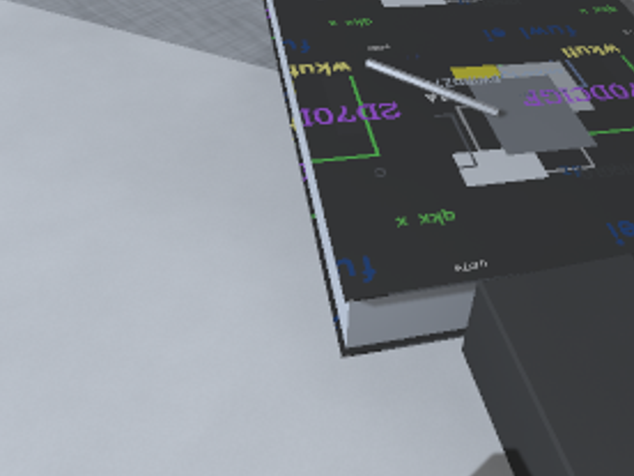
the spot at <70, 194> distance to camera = 0.232 meters
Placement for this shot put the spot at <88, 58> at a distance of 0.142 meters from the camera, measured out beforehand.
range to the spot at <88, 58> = 0.142 meters
